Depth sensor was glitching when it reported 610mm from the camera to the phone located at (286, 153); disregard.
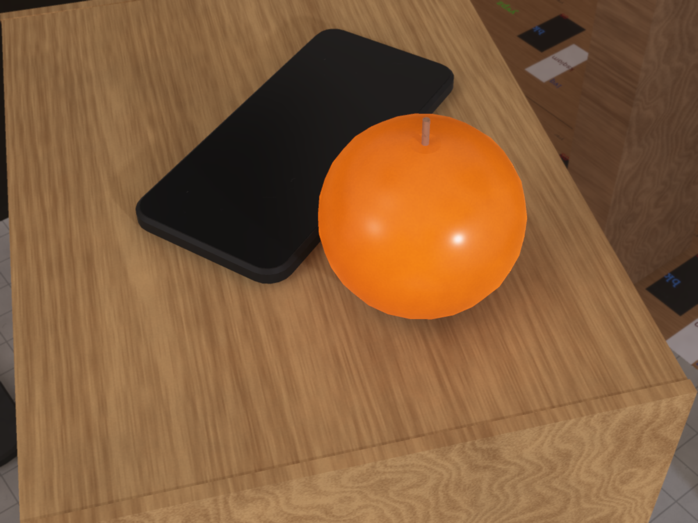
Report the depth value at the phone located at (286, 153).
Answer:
~445mm
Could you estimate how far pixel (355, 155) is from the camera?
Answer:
~363mm
